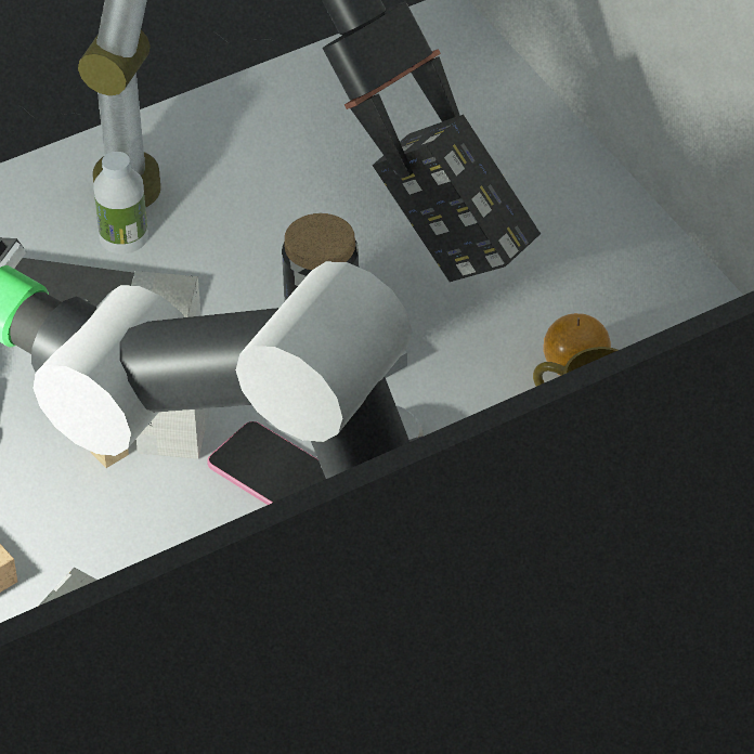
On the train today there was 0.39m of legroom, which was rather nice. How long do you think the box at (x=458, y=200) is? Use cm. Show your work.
Depth ≈ 300.9 cm
Edge pixels: (412, 132), (501, 267)
Span in pixels = √((501 - 412)² + (267 - 132)²) = 162 px
Focal length ≈ 2890 px
Real span = depth · span in pixels / focal length = 300.9 · 162 / 2890 = 16.9 cm
